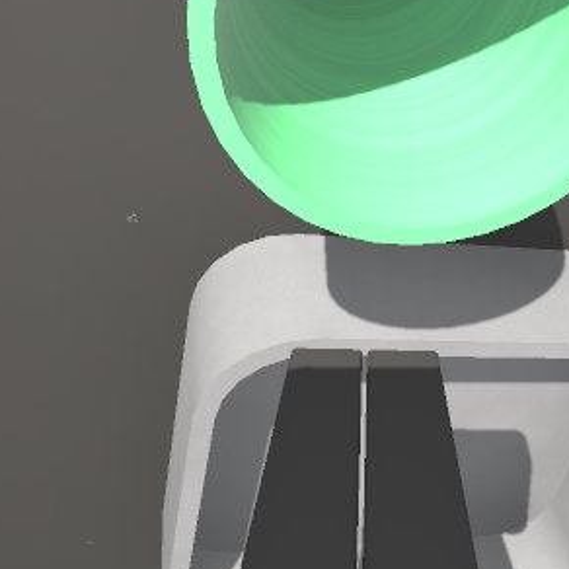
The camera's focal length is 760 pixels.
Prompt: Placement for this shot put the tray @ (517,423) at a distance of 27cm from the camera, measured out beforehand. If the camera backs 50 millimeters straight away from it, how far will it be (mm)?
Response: 320

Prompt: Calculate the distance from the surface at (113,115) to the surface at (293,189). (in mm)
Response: 92

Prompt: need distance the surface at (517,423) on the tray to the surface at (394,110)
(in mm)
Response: 175

